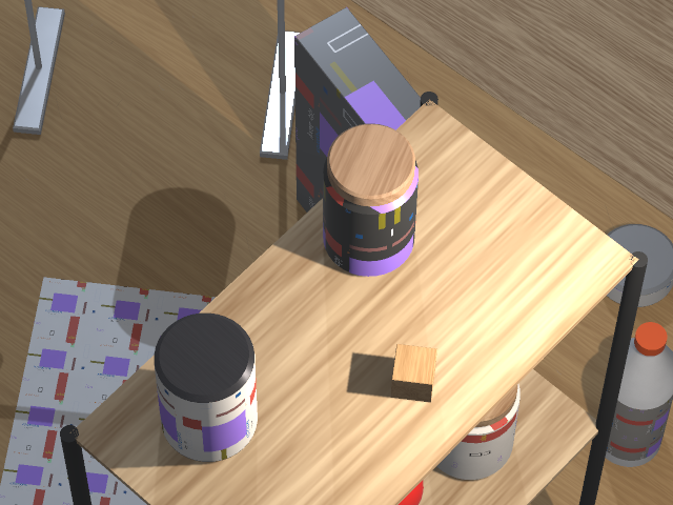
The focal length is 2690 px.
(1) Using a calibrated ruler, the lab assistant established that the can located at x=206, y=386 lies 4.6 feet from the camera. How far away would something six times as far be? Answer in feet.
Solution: 27.6 feet
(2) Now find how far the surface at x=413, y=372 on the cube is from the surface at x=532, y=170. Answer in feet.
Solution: 2 feet
